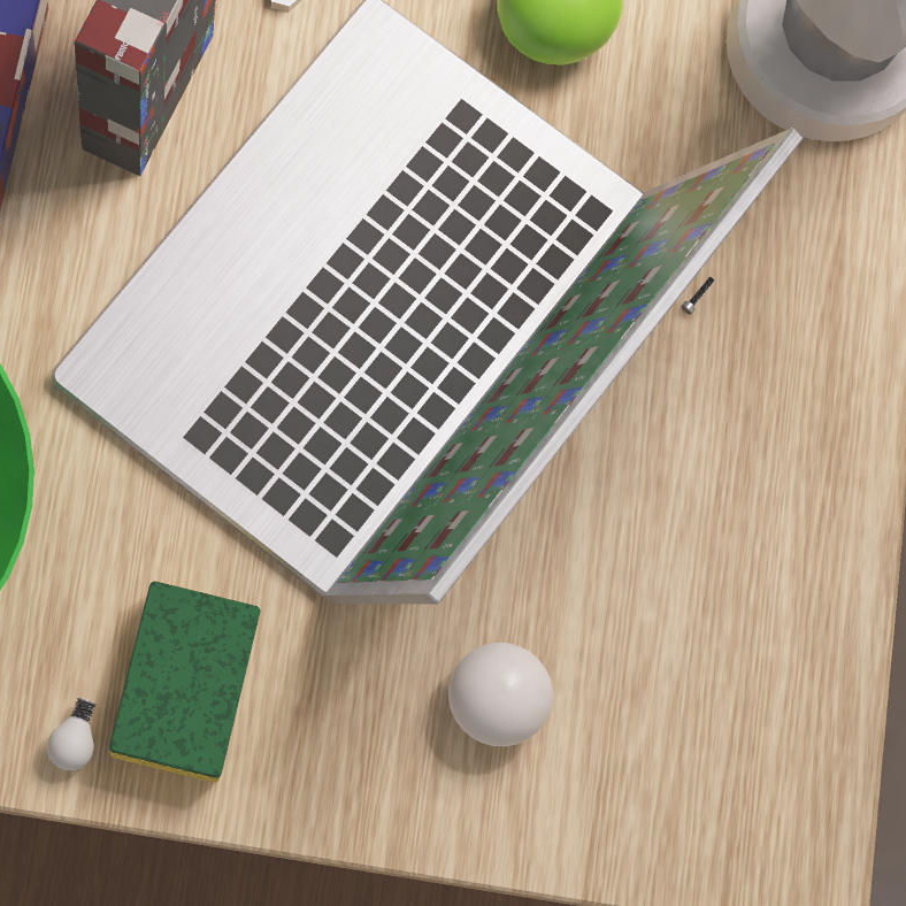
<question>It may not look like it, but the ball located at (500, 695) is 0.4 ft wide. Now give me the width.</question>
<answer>0.4 ft</answer>
